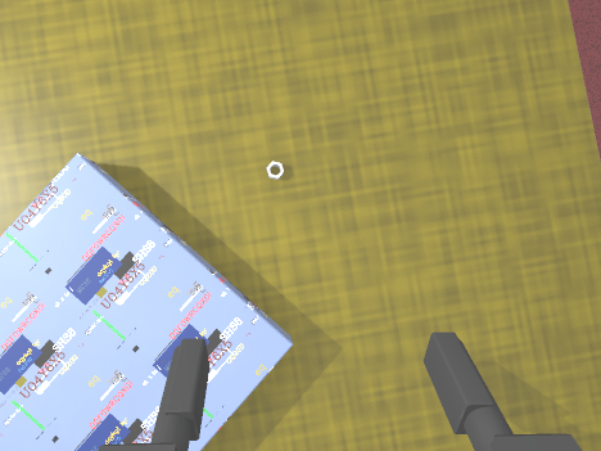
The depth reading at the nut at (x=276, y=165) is 24 cm.
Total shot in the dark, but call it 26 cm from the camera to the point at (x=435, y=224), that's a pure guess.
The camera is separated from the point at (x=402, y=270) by 24.7 cm.
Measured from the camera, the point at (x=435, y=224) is 25.1 cm away.
